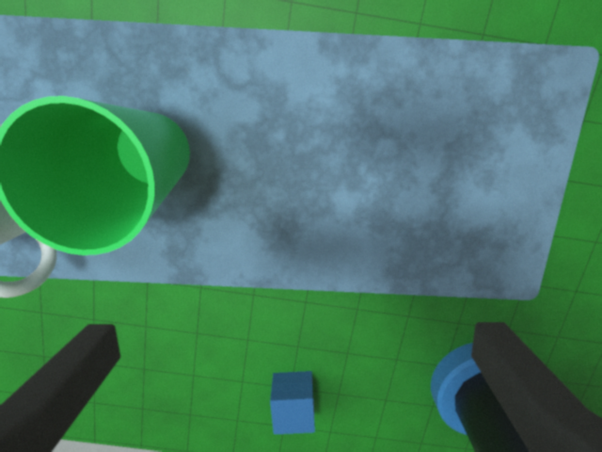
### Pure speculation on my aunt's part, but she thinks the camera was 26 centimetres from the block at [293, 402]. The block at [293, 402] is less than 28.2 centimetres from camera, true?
no

